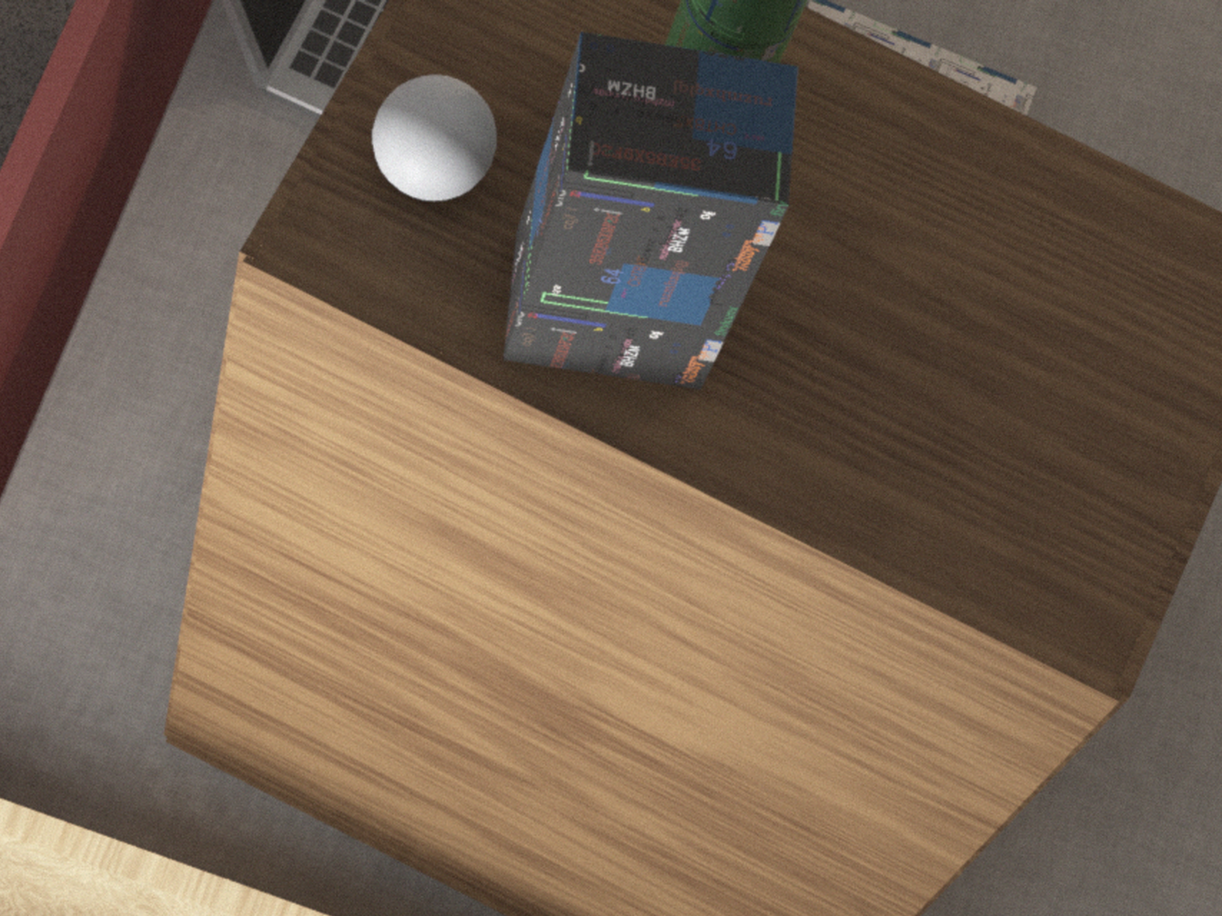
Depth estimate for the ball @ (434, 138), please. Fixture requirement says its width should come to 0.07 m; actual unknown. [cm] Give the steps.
Actual size ≈ 5.6 cm
Opposite edges: (372, 137), (495, 137)
Apparent size = 495 − 372 = 123 px
Focal length ≈ 3190 px
Depth = focal length × actual size / apparent size = 3190 × 5.6 / 123 = 145.2 cm
